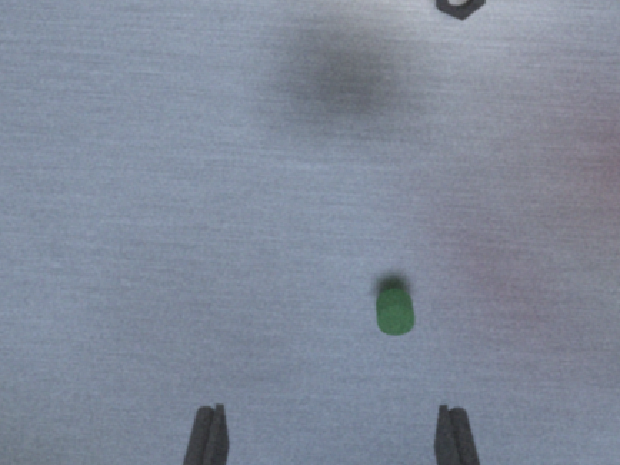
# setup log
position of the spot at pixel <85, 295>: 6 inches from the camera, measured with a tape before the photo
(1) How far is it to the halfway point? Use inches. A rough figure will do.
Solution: That would be 3 inches.
